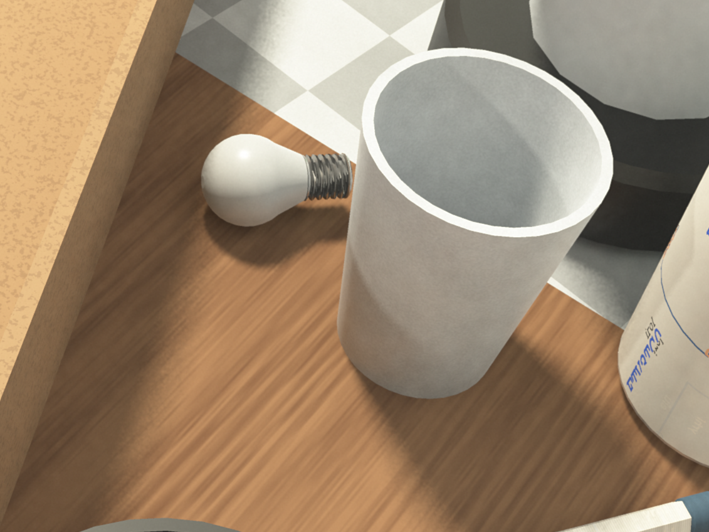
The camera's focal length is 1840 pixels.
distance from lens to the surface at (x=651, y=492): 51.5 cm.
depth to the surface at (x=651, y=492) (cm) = 51.5
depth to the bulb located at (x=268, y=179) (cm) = 53
